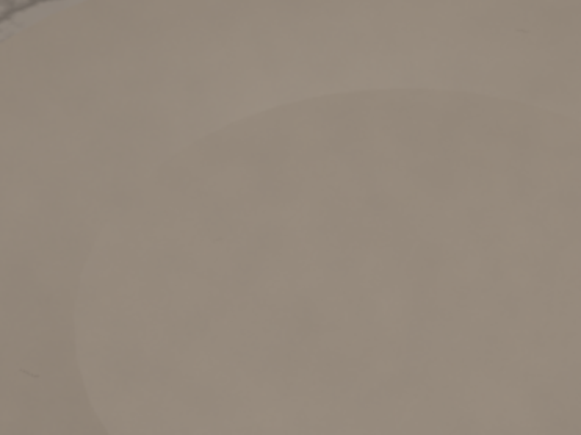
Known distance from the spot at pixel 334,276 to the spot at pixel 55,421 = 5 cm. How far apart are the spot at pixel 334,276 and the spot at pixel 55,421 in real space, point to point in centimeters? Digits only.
5
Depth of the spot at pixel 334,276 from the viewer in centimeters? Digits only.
20
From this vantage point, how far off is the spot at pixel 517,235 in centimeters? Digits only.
21
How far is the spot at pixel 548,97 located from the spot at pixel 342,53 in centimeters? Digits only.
4
